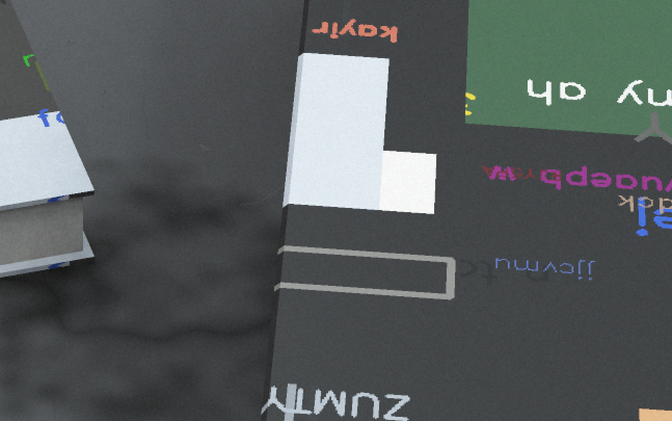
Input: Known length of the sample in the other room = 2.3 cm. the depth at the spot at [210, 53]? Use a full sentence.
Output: Seen from the camera, the spot at [210, 53] lies at a depth of 58.7 cm.
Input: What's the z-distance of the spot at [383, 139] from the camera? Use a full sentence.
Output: Along the camera's viewing axis, the spot at [383, 139] is 44.9 cm out.
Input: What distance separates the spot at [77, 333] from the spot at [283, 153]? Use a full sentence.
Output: A string stretched from the spot at [77, 333] to the spot at [283, 153] would measure 6.2 cm.
